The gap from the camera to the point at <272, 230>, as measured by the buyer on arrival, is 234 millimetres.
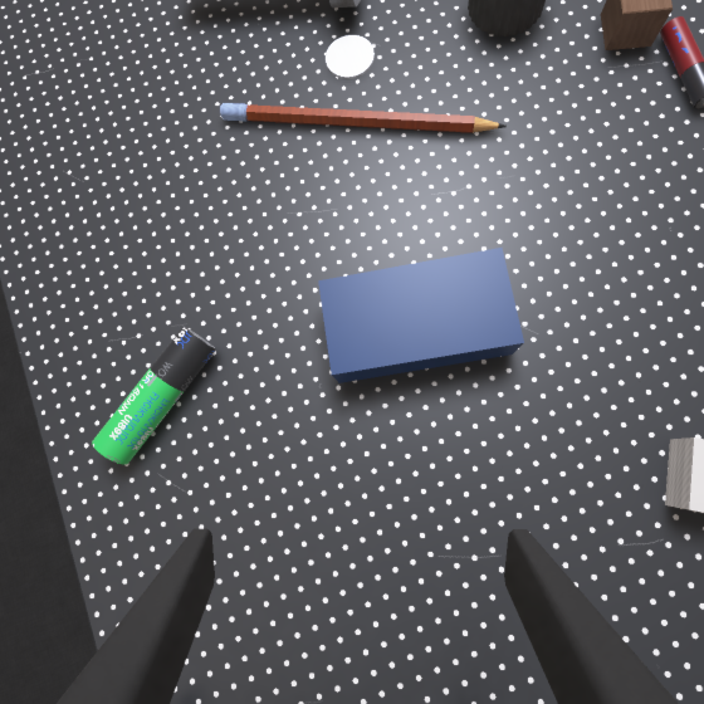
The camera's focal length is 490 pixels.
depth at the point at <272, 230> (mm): 234
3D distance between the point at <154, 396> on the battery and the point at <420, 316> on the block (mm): 115
